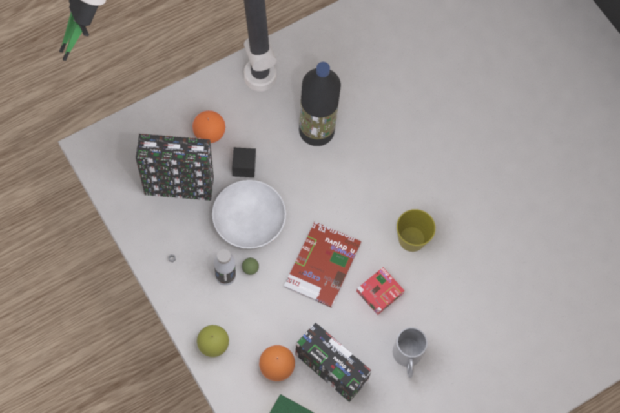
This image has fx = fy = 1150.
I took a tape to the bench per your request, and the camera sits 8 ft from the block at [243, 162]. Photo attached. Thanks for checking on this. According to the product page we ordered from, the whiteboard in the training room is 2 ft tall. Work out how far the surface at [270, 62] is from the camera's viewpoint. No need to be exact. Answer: 8 ft.
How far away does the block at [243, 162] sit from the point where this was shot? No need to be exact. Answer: 8 ft.
